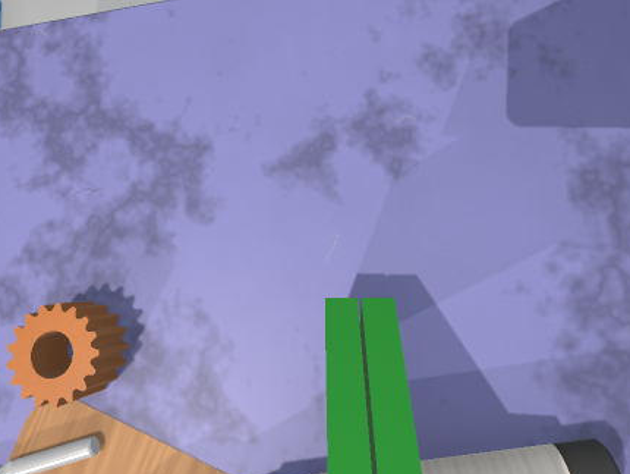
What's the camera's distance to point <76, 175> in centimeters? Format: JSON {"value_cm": 17.5}
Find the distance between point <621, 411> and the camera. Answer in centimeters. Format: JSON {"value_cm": 14.7}
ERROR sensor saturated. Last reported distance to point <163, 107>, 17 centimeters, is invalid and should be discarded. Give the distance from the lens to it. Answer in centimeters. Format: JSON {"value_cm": 17.4}
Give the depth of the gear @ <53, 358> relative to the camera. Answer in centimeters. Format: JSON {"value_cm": 16}
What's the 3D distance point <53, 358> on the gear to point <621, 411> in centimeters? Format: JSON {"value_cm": 17.6}
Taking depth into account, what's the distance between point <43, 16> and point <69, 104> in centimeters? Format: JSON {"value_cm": 103.9}
